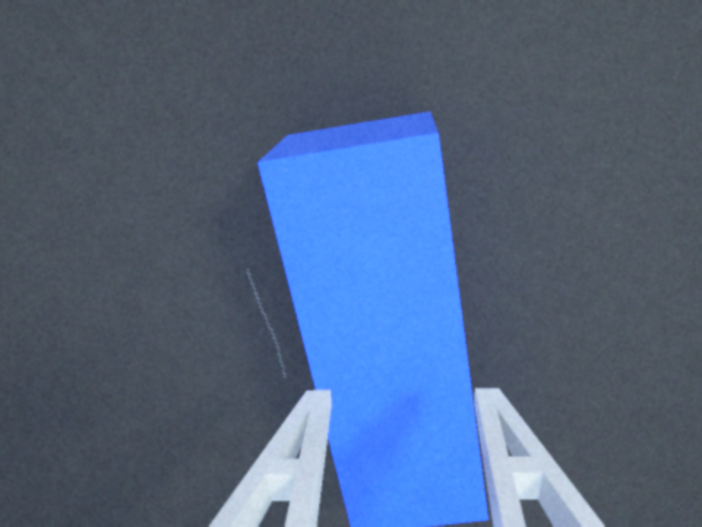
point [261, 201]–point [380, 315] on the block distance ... 5.4 cm
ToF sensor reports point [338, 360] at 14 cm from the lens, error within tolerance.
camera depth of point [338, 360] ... 14 cm
